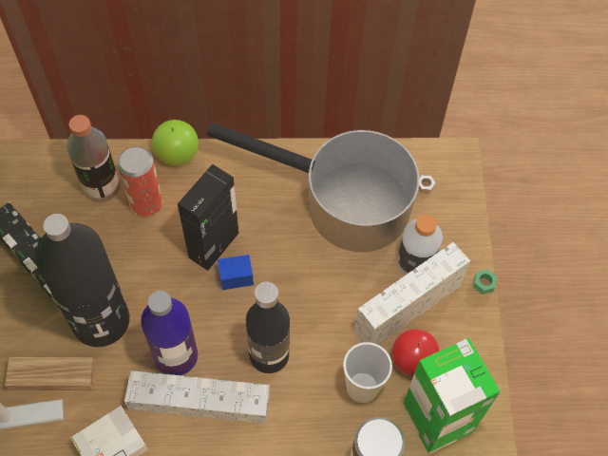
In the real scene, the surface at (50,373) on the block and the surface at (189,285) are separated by 0.24 meters, point to point.
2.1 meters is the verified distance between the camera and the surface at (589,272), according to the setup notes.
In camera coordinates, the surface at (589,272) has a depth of 2.1 meters.
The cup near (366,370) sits 1.35 meters from the camera.
